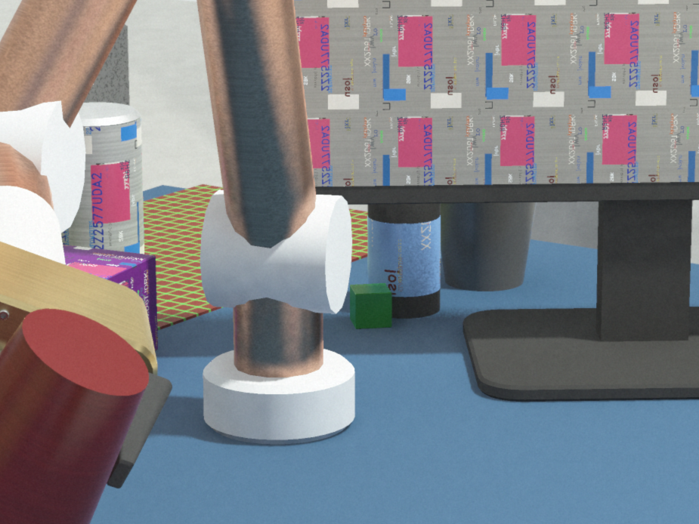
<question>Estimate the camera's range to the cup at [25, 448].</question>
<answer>Roughly 39.3 inches from the viewpoint.</answer>
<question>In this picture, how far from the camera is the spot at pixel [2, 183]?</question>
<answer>It's 46.6 inches away.</answer>
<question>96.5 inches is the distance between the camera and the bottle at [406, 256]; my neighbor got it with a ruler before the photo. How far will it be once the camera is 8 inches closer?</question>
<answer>That comes to 88.5 inches.</answer>
